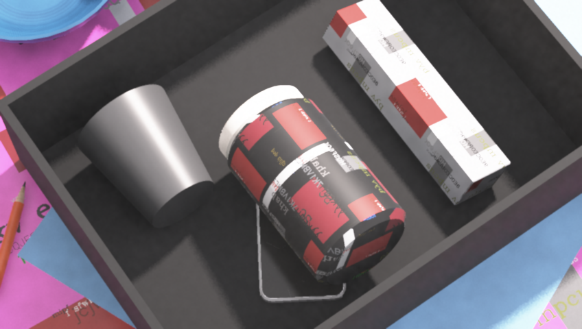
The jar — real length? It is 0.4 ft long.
0.4 ft.
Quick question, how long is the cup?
0.3 ft.
